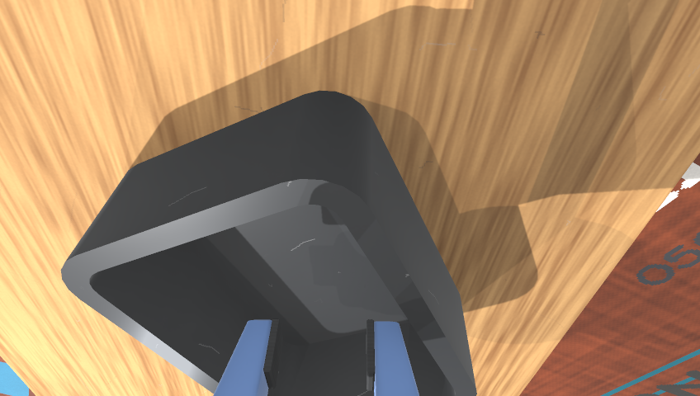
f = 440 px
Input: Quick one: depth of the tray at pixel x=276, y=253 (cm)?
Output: 15.2 cm
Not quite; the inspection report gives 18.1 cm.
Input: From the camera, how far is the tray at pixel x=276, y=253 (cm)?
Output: 18.1 cm
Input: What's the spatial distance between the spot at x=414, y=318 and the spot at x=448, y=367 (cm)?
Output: 3.4 cm
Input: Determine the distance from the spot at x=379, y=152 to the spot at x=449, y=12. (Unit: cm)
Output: 4.3 cm
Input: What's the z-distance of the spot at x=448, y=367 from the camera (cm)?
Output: 15.8 cm
